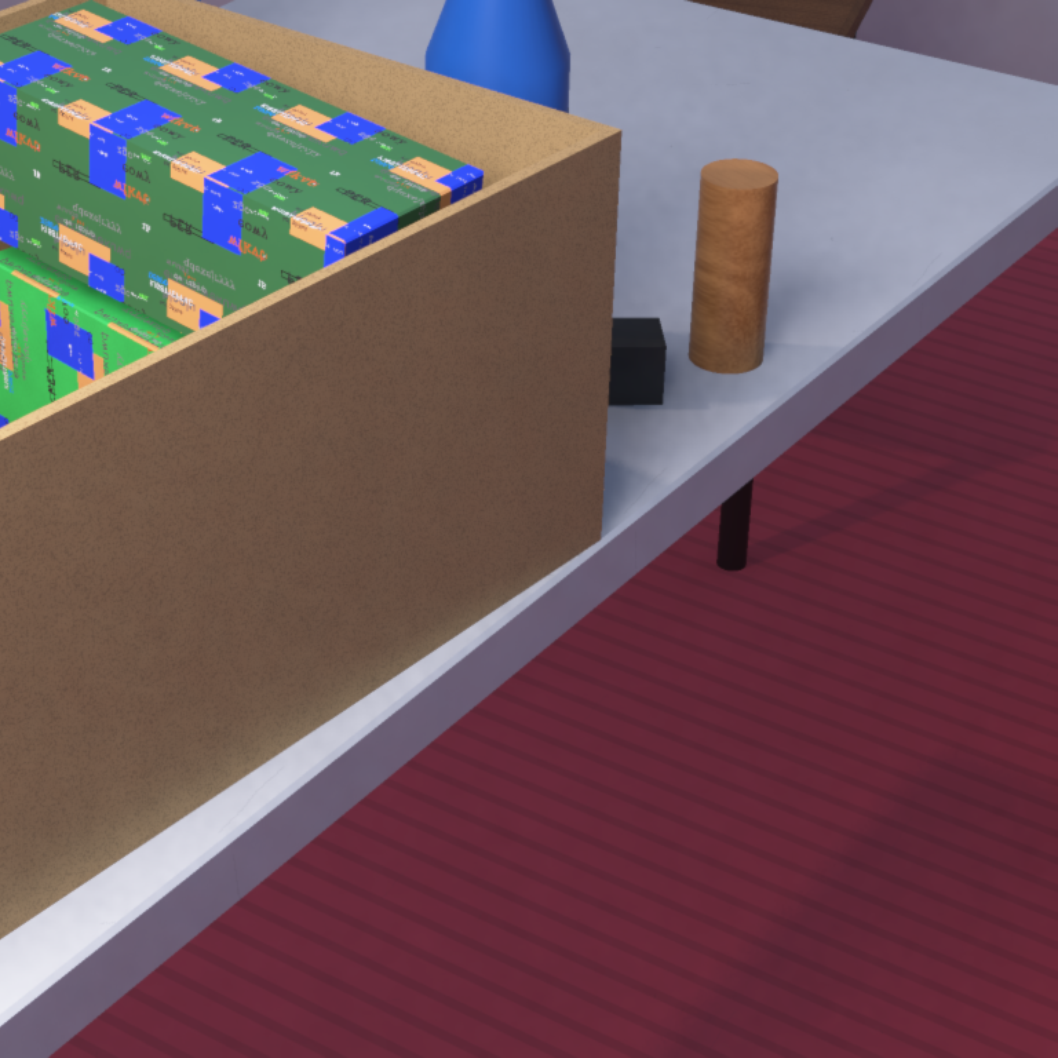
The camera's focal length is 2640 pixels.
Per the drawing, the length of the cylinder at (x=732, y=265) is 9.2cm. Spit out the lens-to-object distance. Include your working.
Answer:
Physical size = 9.2 cm, as given
Edge pixels: (725, 374), (740, 159)
Size in the image = sqrt((740 - 725)^2 + (374 - 159)^2) = 216 px
Distance = focal length * physical size / size in the image = 2640 * 9.2 / 216 = 112.4 cm
